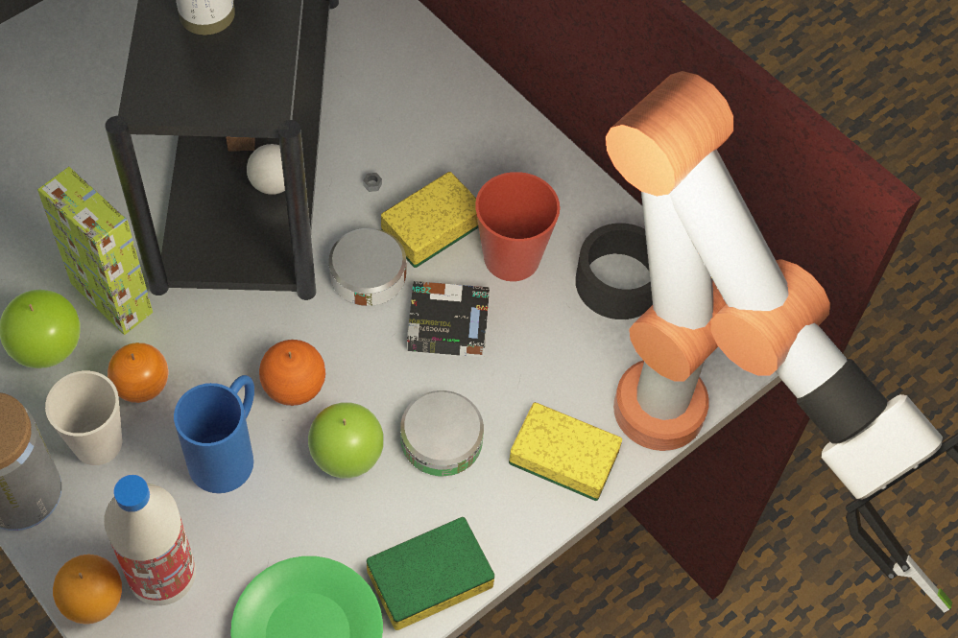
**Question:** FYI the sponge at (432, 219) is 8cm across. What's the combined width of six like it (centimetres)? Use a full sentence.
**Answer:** That would be 48cm.

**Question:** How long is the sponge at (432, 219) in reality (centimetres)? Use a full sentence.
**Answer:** The overall length of the sponge at (432, 219) works out to 11cm.

